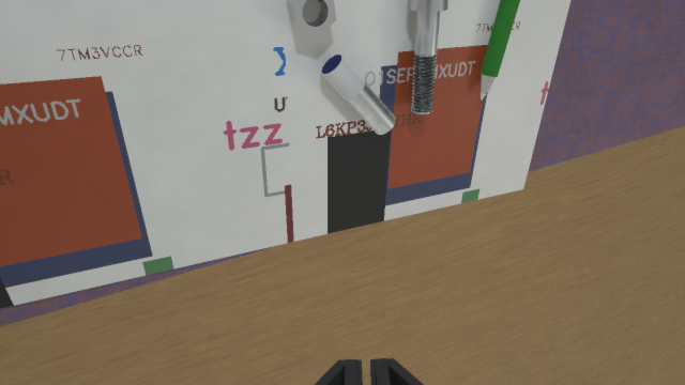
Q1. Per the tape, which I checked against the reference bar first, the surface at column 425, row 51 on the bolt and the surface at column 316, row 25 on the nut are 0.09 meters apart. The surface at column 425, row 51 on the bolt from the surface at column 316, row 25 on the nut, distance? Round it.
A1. No need to estimate: it's 0.09 meters.

